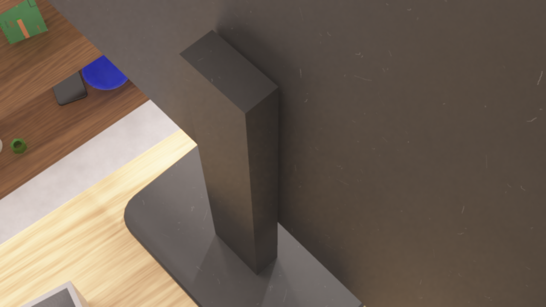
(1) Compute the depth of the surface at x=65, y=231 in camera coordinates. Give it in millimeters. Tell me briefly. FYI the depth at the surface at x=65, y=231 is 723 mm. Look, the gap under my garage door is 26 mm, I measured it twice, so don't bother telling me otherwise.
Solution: Using the given value, 723 mm.
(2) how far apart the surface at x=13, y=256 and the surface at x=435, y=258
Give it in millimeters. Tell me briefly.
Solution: 468 mm
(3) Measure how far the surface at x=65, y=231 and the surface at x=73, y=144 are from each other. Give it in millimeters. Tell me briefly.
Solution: 1206 mm
